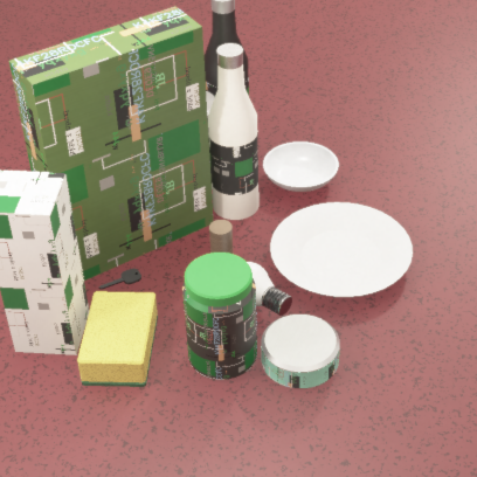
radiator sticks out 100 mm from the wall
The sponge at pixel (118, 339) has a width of 74 mm.
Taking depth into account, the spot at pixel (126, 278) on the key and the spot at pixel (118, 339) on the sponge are 138 mm apart.
